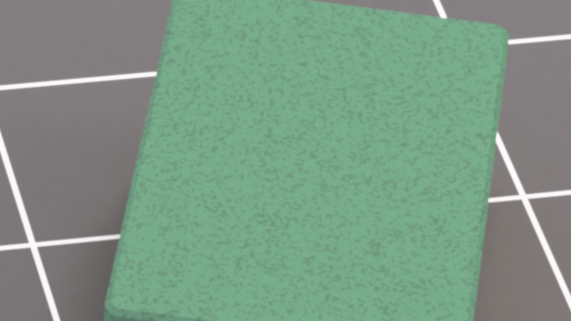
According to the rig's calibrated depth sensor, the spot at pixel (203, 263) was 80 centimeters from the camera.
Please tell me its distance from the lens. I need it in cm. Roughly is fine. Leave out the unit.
80

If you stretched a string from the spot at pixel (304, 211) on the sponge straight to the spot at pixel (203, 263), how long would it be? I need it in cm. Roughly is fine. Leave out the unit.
2

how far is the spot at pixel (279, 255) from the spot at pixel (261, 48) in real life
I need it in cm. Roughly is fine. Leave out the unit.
6

